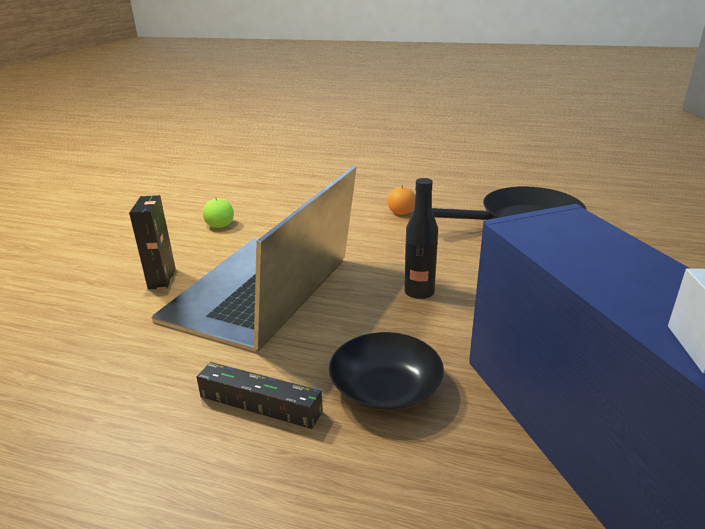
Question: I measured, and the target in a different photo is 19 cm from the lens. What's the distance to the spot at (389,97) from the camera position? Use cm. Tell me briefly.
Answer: About 252 cm from the camera.

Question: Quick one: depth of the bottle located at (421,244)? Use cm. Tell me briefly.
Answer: 102 cm from the camera.

